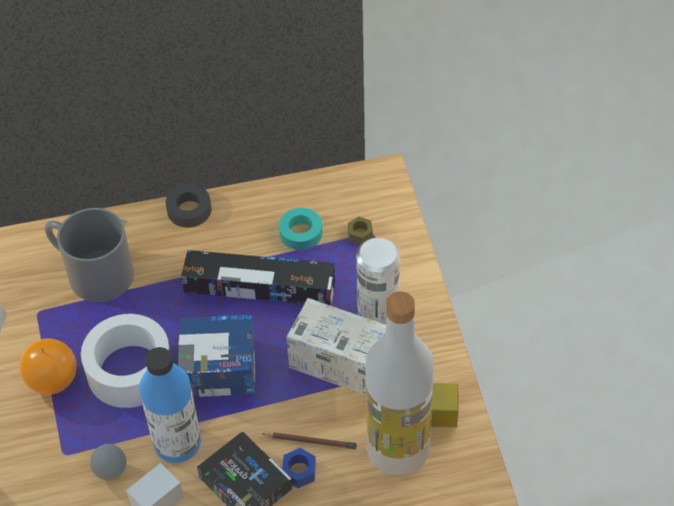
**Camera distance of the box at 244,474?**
5.5 feet

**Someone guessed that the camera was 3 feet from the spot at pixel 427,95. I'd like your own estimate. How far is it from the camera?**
10.7 feet

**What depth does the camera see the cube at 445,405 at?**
5.7 feet

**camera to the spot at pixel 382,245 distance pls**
5.8 feet

